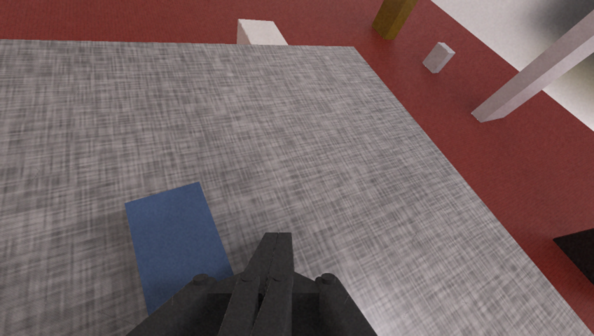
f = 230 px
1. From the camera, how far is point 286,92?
218 mm.
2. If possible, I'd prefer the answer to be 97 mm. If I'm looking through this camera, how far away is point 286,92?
218 mm.
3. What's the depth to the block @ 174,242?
98 mm.
